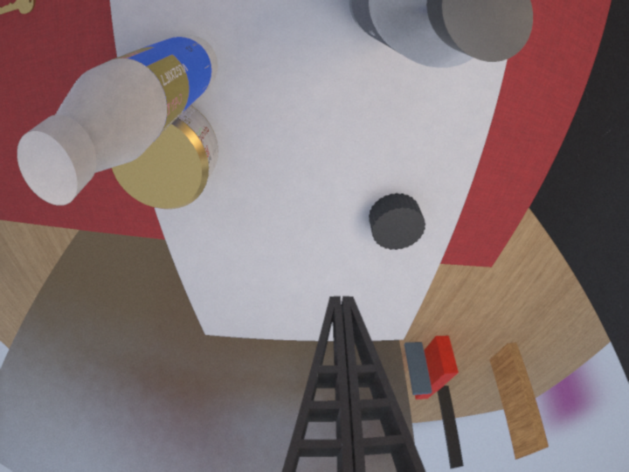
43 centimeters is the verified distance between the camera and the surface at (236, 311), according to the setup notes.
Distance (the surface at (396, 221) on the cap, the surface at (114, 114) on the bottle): 24.5 centimeters
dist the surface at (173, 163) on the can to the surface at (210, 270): 17.6 centimeters
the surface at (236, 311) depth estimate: 43 centimeters
